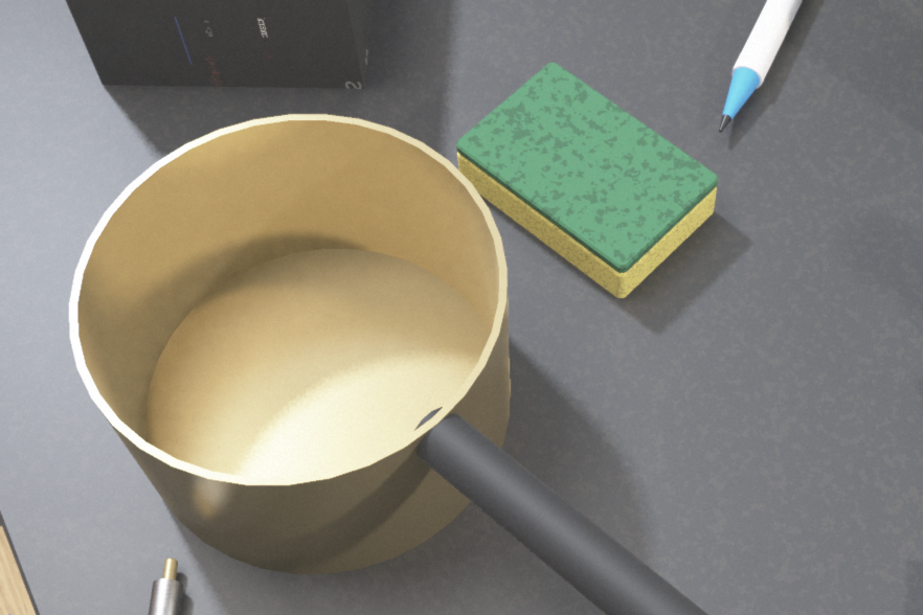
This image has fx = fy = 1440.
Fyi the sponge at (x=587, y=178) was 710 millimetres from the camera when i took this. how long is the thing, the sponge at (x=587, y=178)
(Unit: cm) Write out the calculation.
Depth = 71.0 cm (given)
Edges: (497, 108), (678, 245)
Apparent size = √((678 - 497)² + (245 - 108)²) = 227 px
Real size = depth · apparent size / focal length = 71.0 · 227 / 1440 = 11.2 cm
